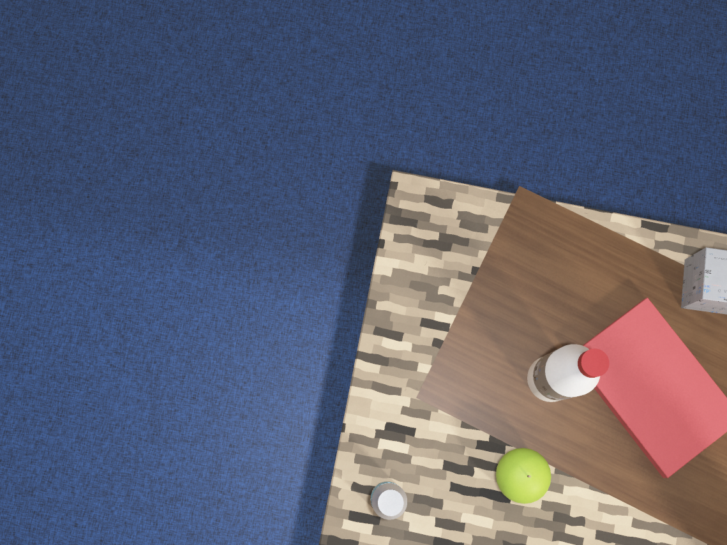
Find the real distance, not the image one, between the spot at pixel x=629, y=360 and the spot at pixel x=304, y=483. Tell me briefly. It's about 82 cm.
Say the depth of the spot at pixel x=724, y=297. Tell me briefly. Maybe 119 cm.
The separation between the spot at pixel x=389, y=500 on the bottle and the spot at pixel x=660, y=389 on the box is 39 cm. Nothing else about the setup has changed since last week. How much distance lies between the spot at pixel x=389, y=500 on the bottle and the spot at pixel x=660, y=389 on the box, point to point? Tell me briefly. I get 39 cm.
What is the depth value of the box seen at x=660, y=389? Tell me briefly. 124 cm.
